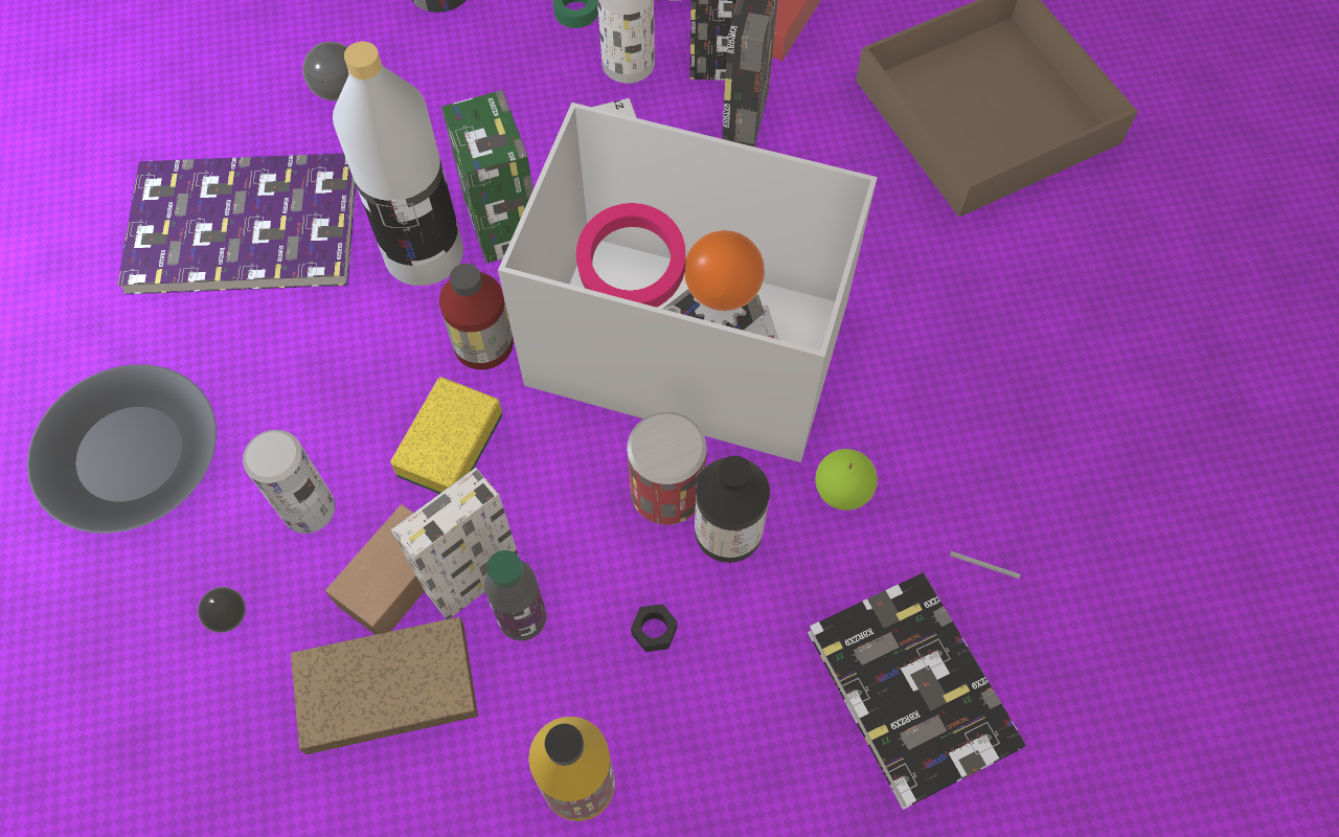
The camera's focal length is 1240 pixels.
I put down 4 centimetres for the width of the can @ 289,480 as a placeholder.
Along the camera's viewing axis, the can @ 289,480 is 113 centimetres out.
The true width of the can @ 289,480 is 5 centimetres.
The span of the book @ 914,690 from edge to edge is 13 centimetres.
